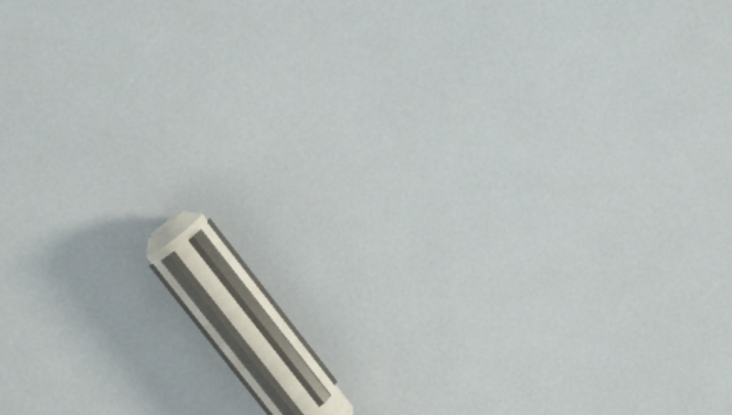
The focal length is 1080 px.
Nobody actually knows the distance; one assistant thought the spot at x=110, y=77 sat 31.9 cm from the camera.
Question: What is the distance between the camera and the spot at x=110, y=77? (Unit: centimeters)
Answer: 23.6

